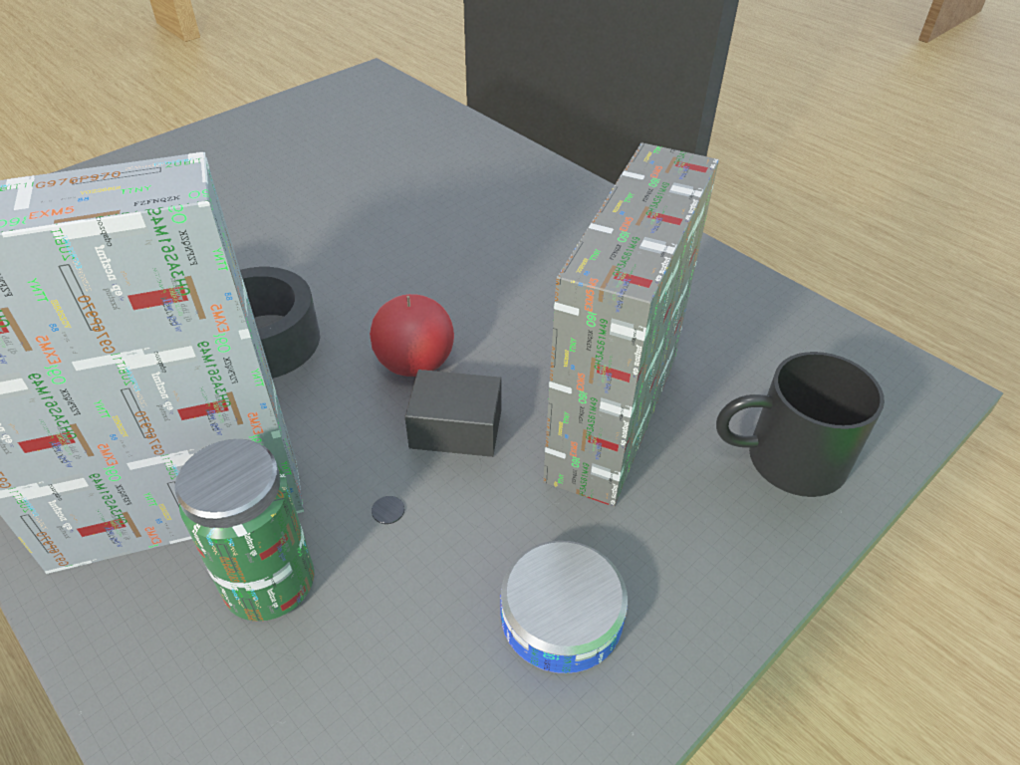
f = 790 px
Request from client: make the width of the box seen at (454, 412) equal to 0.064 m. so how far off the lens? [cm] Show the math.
True size ≈ 7.4 cm
Edges: (407, 408), (499, 417)
Size in pixels = √((499 − 407)² + (417 − 408)²) = 92 px
Distance = focal length × true size ÷ size in pixels = 790 × 7.4 ÷ 92 = 63.5 cm
